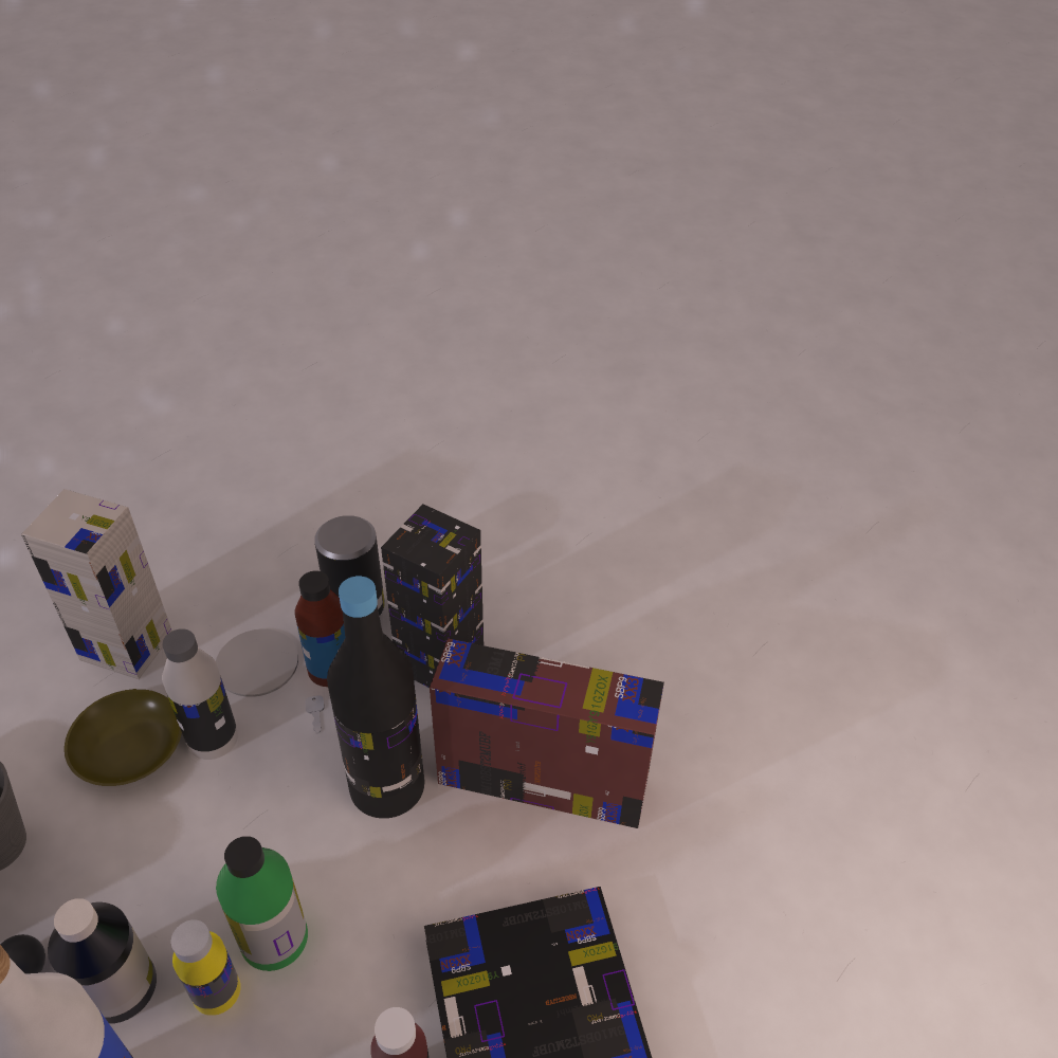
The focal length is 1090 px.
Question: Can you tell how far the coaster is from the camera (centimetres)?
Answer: 120.3 centimeters

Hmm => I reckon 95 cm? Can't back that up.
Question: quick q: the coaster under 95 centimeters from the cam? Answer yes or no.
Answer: No

